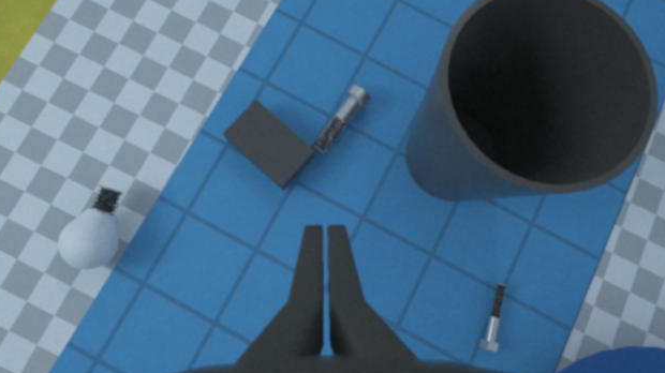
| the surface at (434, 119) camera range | 17.4cm |
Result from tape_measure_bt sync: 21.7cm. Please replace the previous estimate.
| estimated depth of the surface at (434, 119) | 21.7cm |
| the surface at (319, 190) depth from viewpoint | 32.7cm |
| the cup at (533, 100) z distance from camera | 27.9cm |
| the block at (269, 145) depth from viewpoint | 30.9cm |
